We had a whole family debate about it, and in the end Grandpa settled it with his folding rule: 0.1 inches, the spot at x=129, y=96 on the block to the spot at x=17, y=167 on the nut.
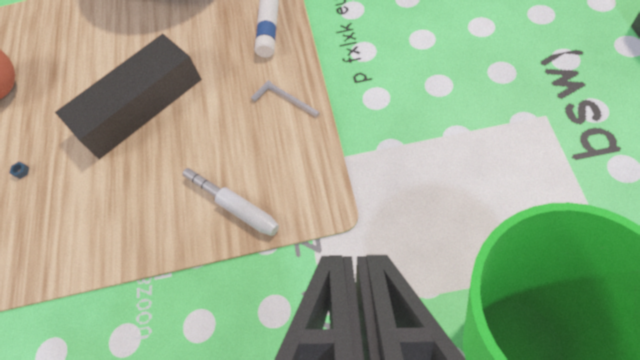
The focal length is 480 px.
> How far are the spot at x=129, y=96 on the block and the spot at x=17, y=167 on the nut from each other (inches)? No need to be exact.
Roughly 4 inches. The 0.1 inches figure must have the wrong number or unit.
